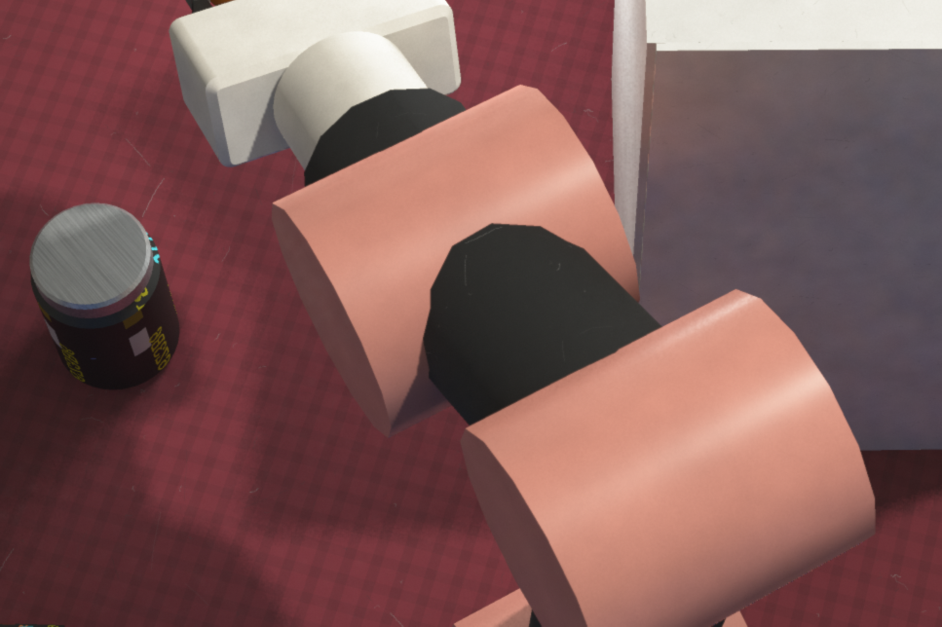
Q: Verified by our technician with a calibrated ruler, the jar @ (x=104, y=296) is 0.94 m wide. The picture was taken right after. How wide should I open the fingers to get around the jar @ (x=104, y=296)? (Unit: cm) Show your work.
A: 0.94 m can't be right, so I'll go by the picture.
Depth ≈ 136.0 cm
Edge pixels: (44, 320), (163, 271)
Size in pixels = √((163 - 44)² + (320 - 271)²) = 129 px
Focal length ≈ 2490 px
Physical size = depth × size in pixels / focal length = 136.0 × 129 / 2490 = 7.0 cm
